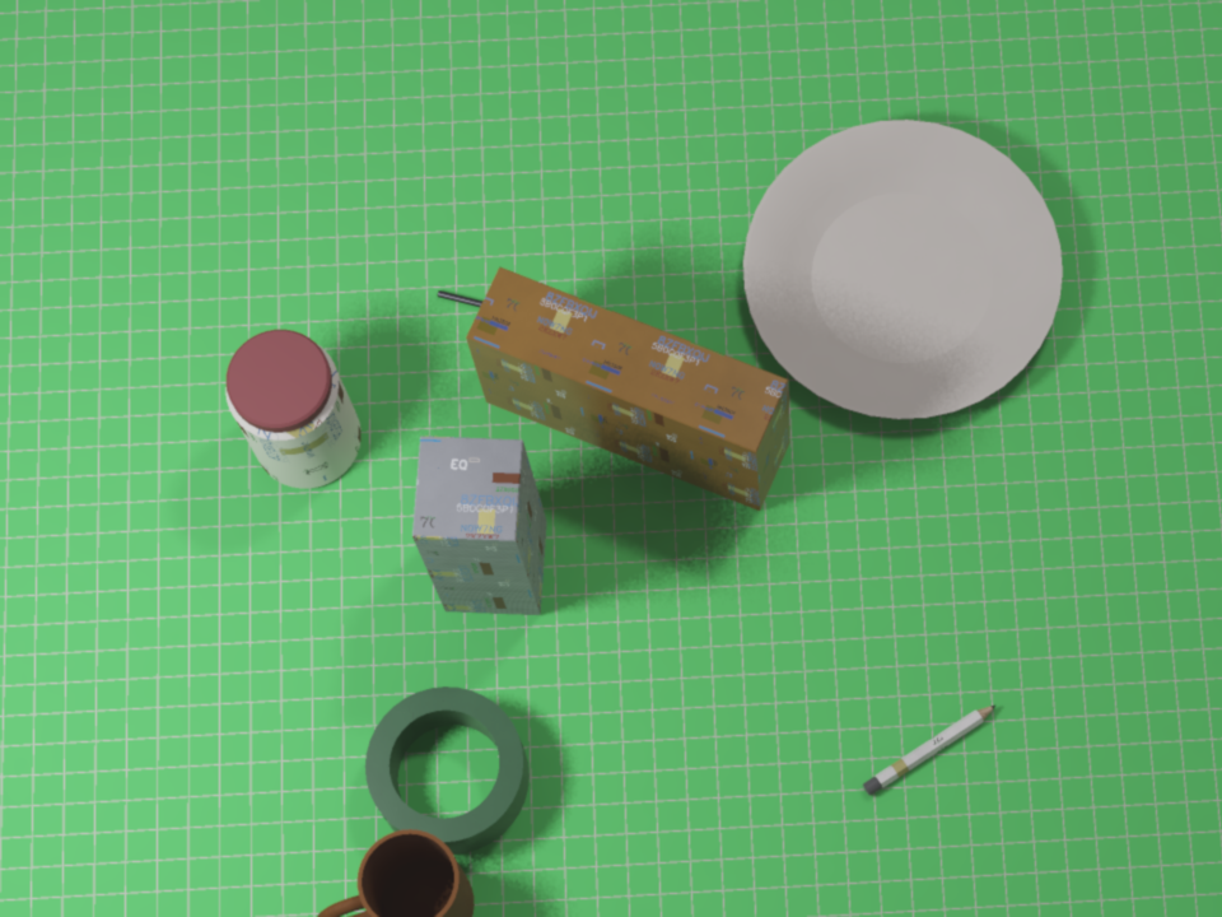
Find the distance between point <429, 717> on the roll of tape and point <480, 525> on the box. Point <429, 717> on the roll of tape and point <480, 525> on the box are 0.19 meters apart.
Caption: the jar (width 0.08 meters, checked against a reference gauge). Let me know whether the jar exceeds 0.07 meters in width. Yes.
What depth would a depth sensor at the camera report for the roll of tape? The roll of tape is at a depth of 2.35 meters.
